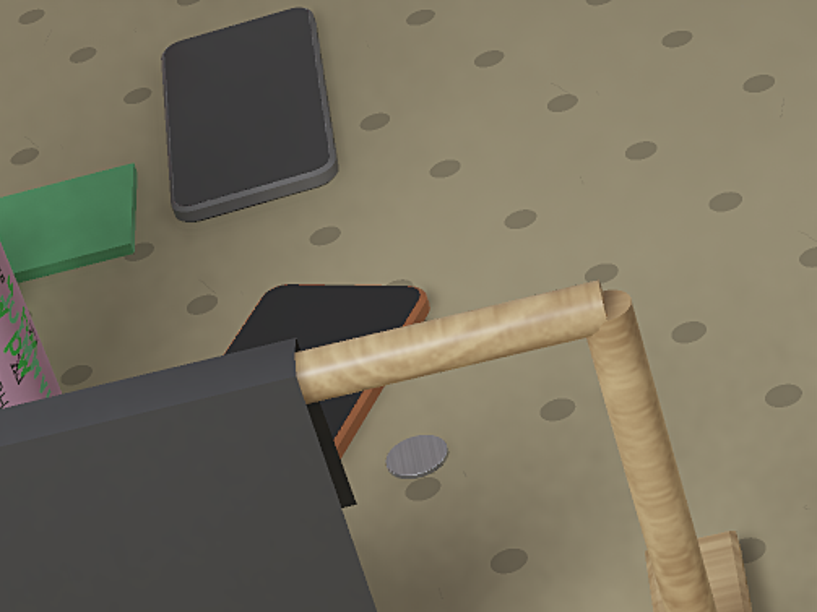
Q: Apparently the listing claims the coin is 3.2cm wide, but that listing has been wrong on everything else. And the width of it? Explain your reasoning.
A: Distance from the camera ≈ 112.6 cm
Endpoints: (386, 467), (447, 447)
Span in the image = √((447 − 386)² + (467 − 447)²) = 64 px
Focal length ≈ 3220 px
Physical span = distance from the camera × span in the image ÷ focal length = 112.6 × 64 ÷ 3220 = 2.2 cm
